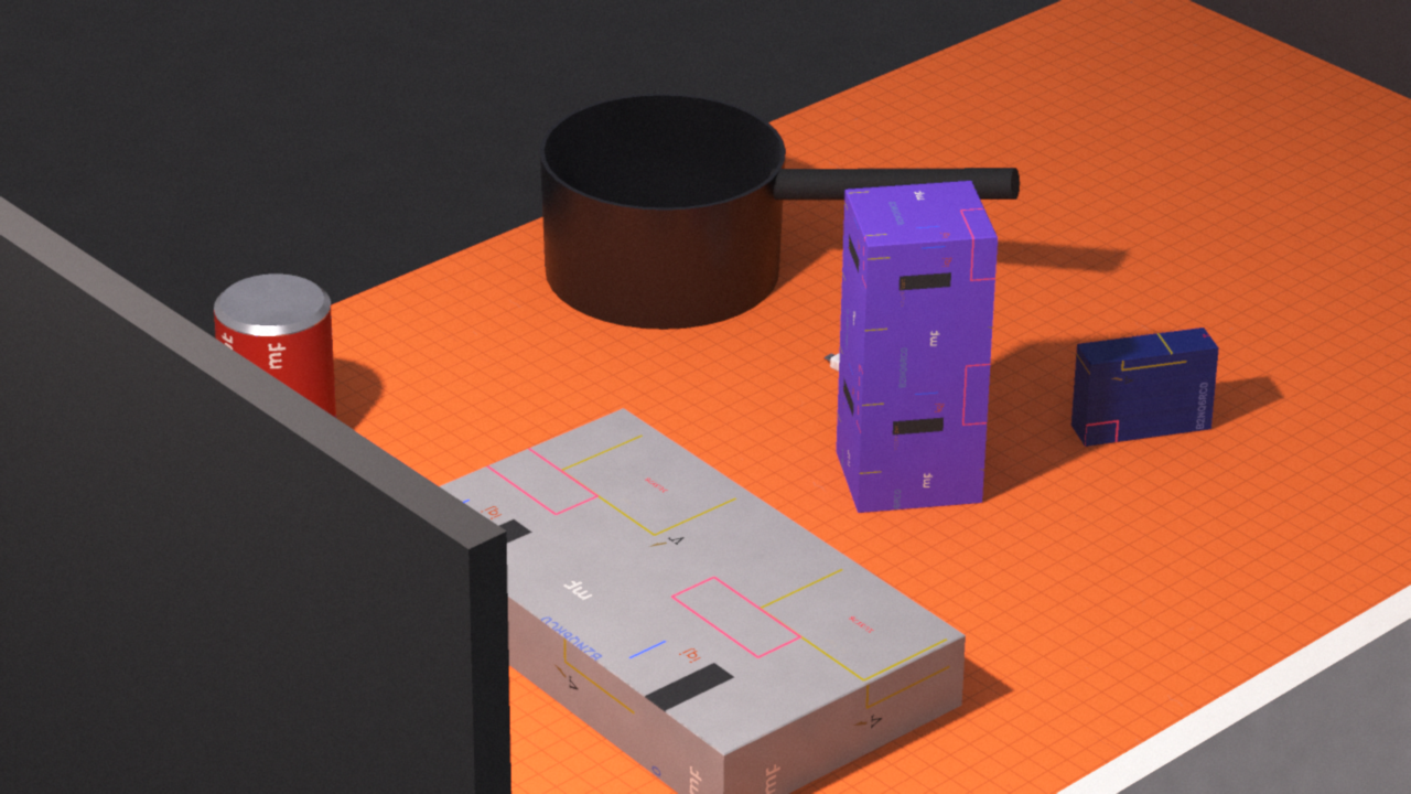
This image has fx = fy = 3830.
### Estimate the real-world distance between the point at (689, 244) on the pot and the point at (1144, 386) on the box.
1.1 feet

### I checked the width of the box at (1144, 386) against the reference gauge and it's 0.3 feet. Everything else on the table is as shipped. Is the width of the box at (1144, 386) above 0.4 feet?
Nope

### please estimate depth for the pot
8.2 feet

